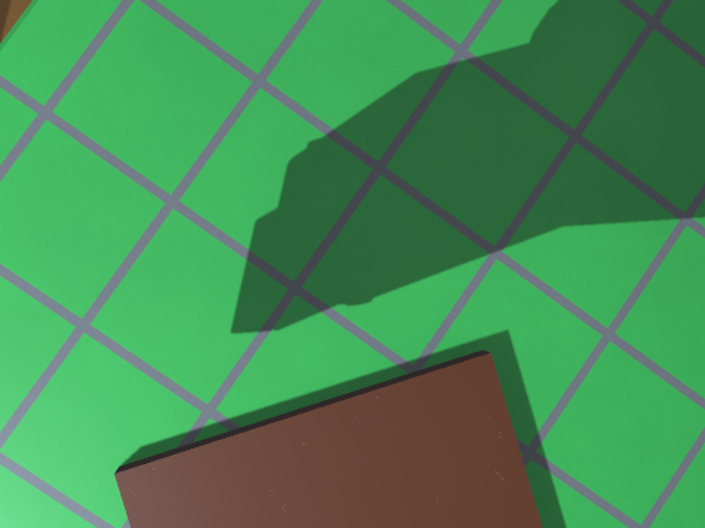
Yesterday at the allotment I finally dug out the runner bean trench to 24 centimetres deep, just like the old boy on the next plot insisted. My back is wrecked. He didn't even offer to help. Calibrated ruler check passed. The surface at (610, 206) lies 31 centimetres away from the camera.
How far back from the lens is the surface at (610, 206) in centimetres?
31 centimetres
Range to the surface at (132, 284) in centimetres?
28.7 centimetres
